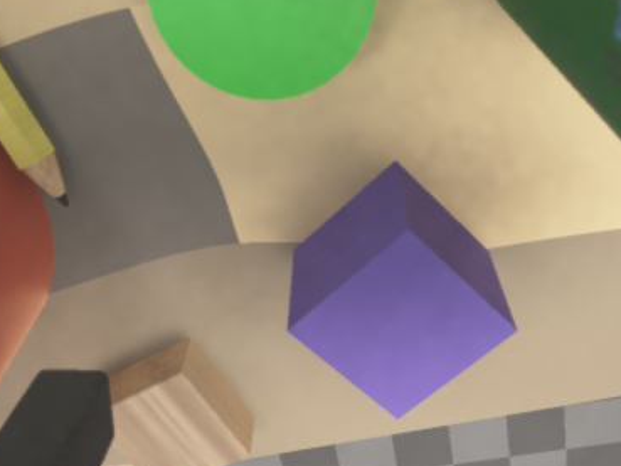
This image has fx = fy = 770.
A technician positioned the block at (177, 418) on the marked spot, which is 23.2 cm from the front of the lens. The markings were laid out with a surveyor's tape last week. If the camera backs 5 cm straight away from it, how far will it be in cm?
28.2
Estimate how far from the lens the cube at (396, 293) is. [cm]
18.3
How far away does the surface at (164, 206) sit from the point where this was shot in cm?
21.8
